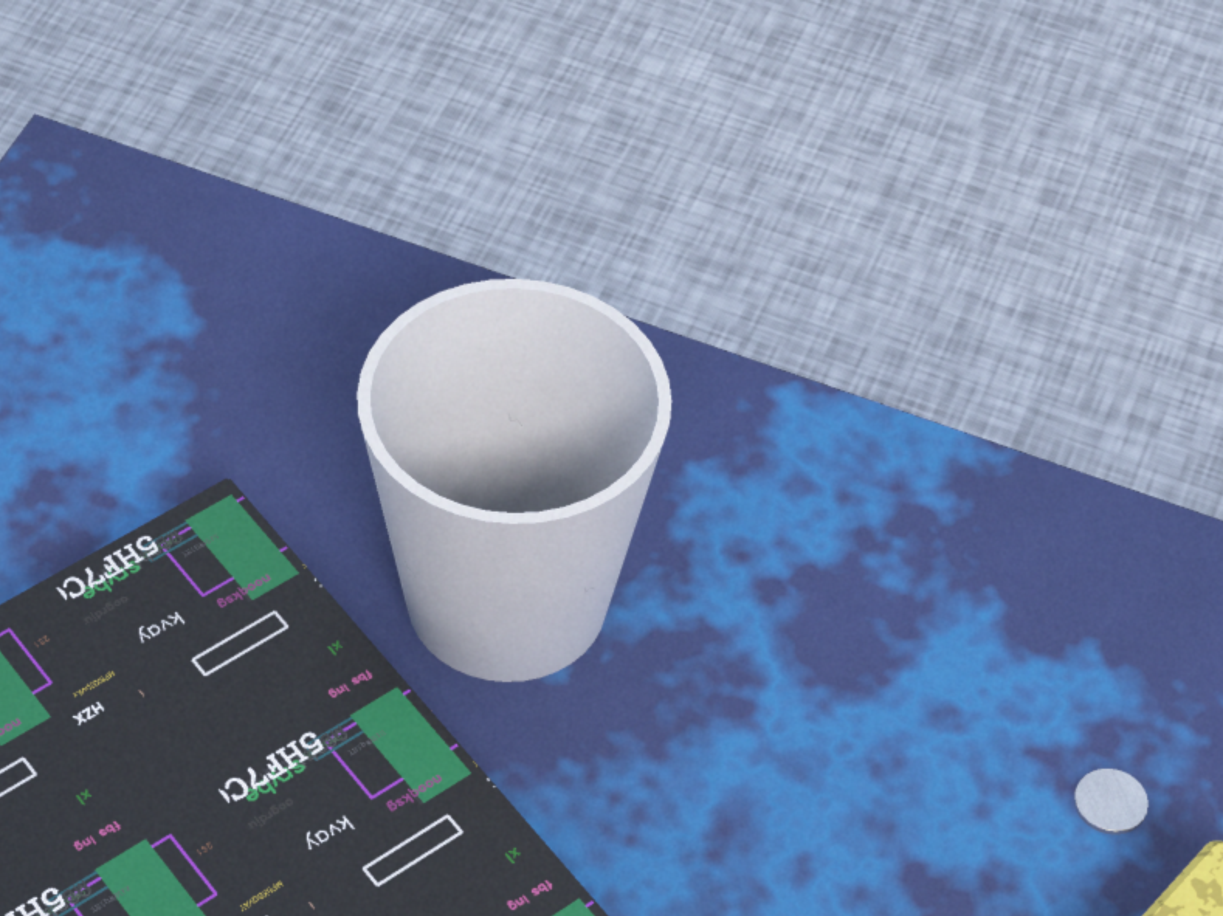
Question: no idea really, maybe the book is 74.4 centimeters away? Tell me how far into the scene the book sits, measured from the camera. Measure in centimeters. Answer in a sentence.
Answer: The book sits 67 centimeters from the camera.

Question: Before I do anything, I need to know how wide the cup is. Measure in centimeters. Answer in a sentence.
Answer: Edge to edge, the cup spans 6.8 centimeters.

